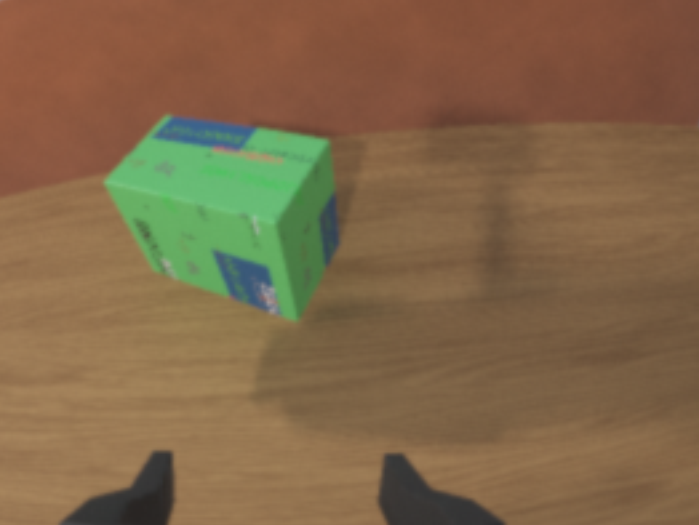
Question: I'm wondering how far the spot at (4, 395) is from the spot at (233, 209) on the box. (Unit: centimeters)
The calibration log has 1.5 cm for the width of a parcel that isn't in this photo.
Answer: about 20.2 cm

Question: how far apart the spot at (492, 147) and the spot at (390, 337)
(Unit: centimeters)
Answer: about 18.8 cm

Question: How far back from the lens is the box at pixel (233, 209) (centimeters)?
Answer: about 21.4 cm

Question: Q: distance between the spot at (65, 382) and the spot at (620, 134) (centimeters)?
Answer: about 47.7 cm

